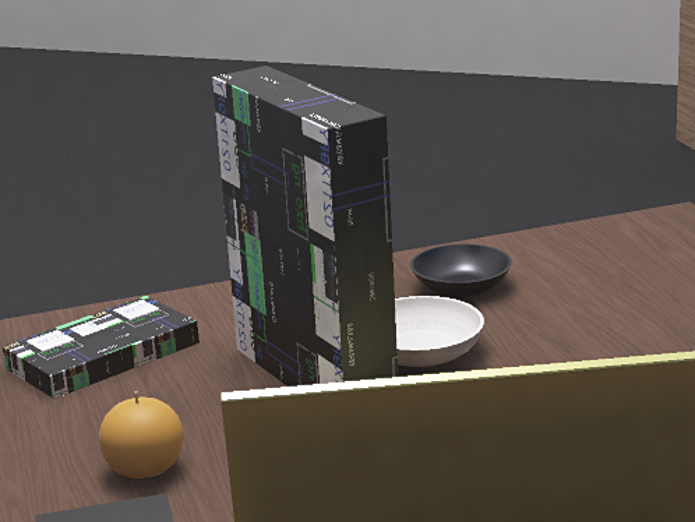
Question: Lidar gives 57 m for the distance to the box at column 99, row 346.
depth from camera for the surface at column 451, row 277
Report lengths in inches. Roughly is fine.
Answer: approximately 63 in

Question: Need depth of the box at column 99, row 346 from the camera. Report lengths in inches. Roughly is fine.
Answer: That 57 m doesn't fit this picture. I'd estimate 57 in.

